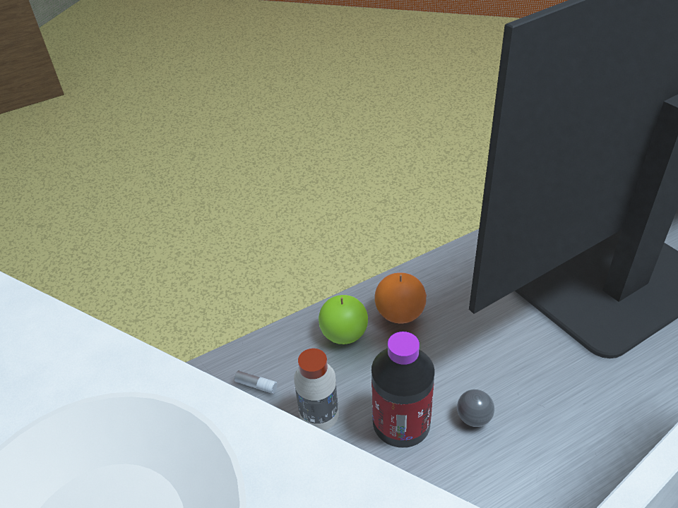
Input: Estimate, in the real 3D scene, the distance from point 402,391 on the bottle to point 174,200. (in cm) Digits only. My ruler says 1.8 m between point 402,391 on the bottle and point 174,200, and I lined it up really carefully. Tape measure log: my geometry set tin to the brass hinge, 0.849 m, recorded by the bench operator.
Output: 180
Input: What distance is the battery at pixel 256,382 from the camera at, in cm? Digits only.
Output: 64.1
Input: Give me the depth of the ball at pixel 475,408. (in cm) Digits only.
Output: 58.5
